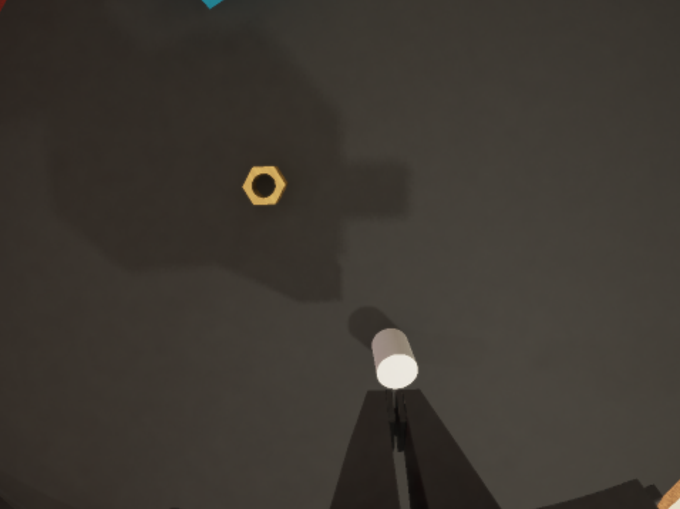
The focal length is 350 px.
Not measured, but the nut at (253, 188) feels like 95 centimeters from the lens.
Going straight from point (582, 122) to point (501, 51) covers 5.6 centimeters.
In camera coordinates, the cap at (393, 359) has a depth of 14.2 centimeters.
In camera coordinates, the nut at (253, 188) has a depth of 14.5 centimeters.
